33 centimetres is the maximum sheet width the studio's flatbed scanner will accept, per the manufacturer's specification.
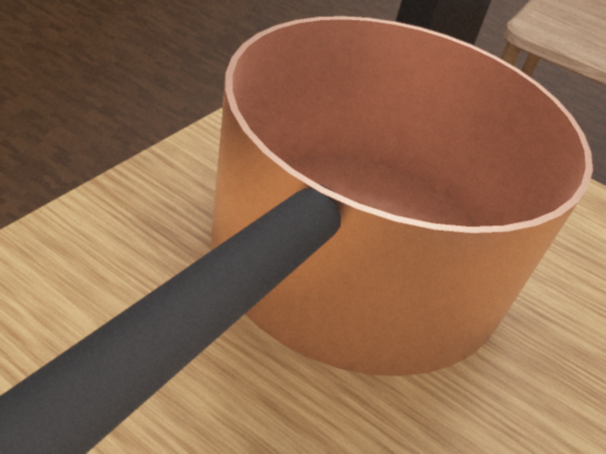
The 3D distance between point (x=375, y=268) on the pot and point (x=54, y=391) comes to 15 centimetres.
